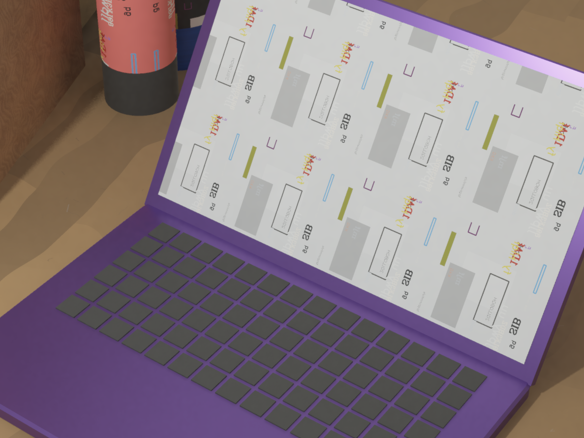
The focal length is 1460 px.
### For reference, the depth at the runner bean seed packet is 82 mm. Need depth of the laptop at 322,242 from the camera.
The camera is 982 mm from the laptop at 322,242.

